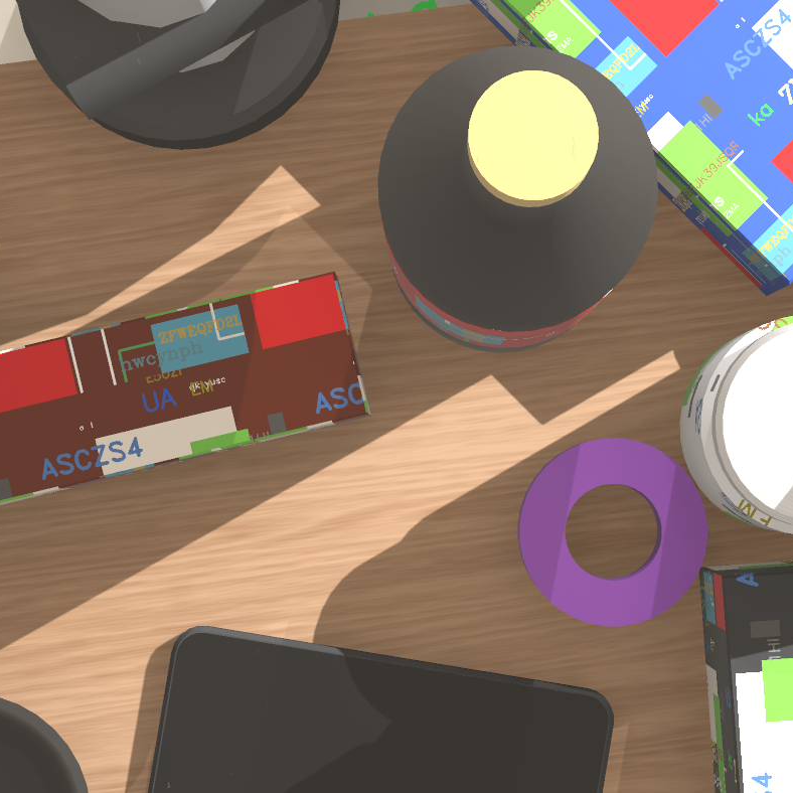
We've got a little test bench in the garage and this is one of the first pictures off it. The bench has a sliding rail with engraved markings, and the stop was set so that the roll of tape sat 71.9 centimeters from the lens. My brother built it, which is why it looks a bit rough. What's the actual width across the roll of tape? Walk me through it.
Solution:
Distance from the camera ≈ 71.9 cm (from the question)
Edges: (518, 531), (706, 531)
Apparent span = 706 - 518 = 188 px
Focal length ≈ 2800 px
Real span = distance from the camera * apparent span / focal length = 71.9 * 188 / 2800 = 4.8 cm
